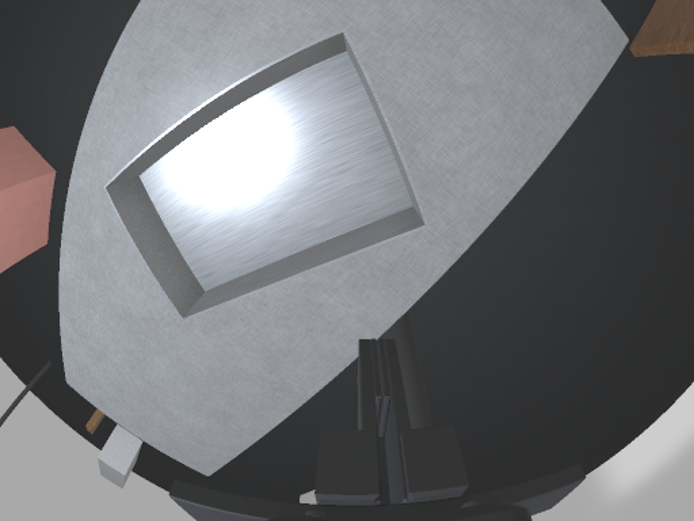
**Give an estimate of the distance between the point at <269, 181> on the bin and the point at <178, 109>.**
5.7 in

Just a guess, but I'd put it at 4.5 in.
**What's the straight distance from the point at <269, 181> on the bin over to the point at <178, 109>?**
5.7 in

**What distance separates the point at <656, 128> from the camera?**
28.8 in

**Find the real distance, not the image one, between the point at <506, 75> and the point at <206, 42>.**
12.8 in

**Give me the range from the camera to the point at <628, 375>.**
54 in

